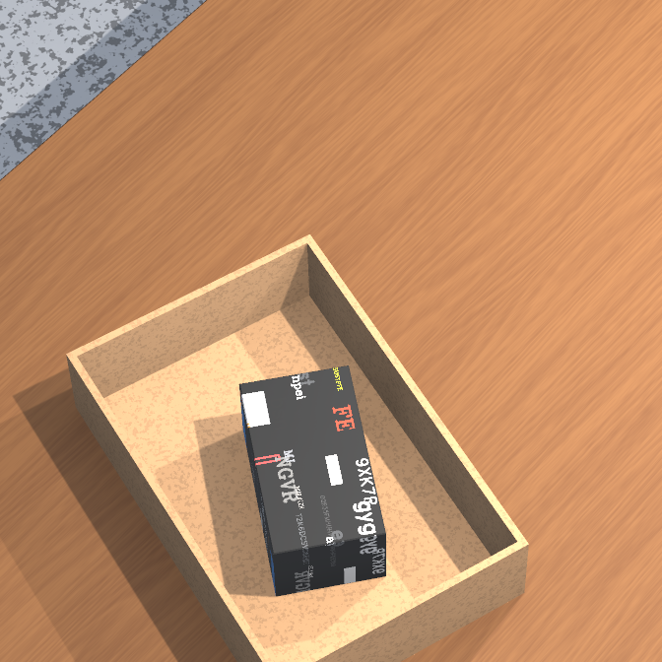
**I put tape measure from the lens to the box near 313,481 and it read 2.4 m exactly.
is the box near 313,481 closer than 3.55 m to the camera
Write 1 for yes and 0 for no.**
1

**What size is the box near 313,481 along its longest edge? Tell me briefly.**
It's 0.18 m long.

